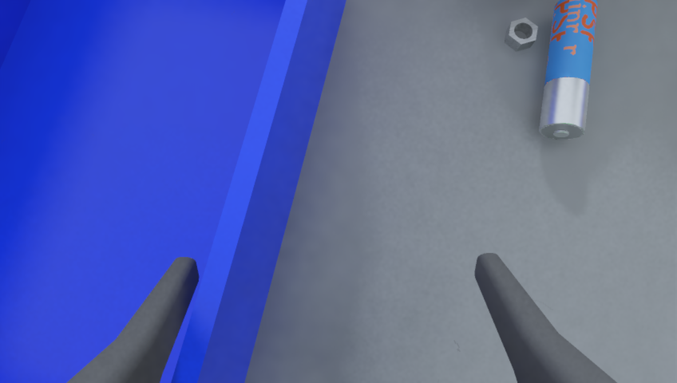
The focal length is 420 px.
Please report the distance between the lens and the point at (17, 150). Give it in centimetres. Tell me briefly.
Close to 20.5 cm.
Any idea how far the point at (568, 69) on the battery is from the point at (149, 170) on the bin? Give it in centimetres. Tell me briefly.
Straight line: 19.7 cm.
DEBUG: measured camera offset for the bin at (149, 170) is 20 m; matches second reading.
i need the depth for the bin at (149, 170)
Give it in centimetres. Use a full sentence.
About 20 cm, going by the photo. Is 20 m a typo?
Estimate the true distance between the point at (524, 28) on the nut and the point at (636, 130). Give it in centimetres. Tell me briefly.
It's about 7.1 cm.
